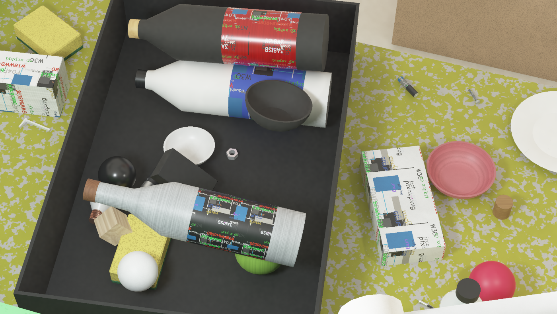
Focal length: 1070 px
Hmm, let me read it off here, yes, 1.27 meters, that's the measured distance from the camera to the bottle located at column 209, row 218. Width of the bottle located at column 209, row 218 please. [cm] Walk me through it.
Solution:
Depth = 127.0 cm (given)
Endpoints: (186, 241), (198, 187)
Span in pixels = √((198 - 186)² + (241 - 187)²) = 55 px
True span = depth × span in pixels / focal length = 127.0 × 55 / 1070 = 6.5 cm
